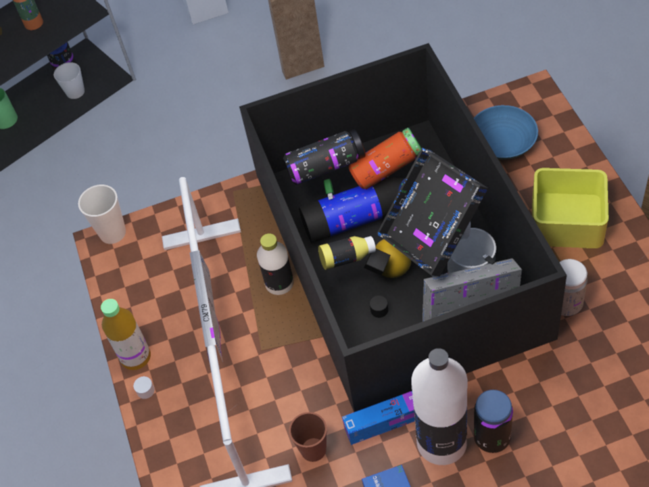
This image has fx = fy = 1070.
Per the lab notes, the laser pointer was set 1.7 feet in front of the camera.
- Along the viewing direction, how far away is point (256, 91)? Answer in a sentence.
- It's 12 feet away.
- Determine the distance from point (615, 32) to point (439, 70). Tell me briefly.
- Looks like 5 feet.
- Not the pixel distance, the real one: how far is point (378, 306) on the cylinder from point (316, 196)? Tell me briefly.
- Around 1 foot.
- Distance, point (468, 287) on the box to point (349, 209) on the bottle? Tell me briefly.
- About 1 foot.
